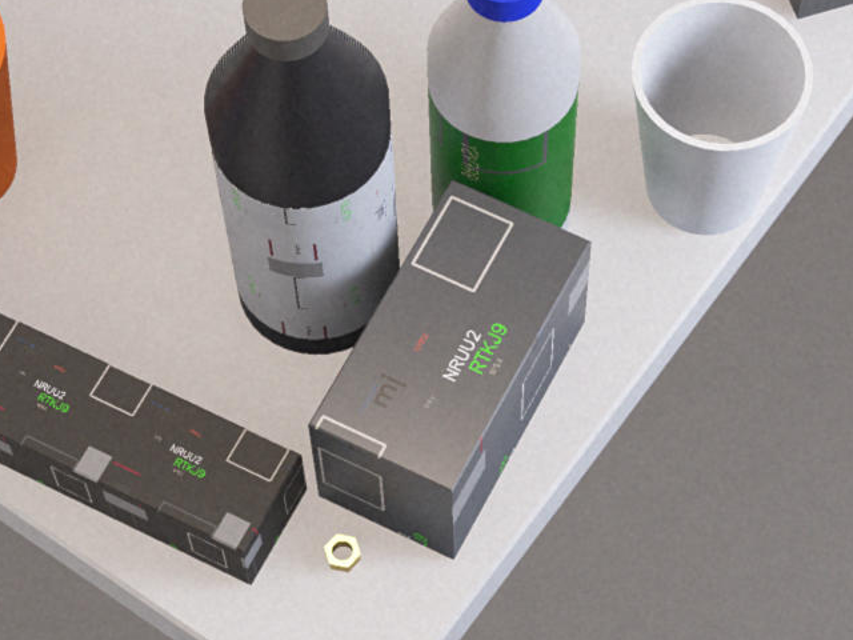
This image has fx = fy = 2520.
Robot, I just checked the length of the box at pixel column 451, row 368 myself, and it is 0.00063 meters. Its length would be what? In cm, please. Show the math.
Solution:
0.00063 meters can't be right, so I'll go by the picture.
Depth ≈ 101.2 cm
Edges: (367, 517), (532, 216)
Size in the image = √((532 - 367)² + (517 - 216)²) = 343 px
Real size = depth × size in the image / focal length = 101.2 × 343 / 2520 = 13.8 cm
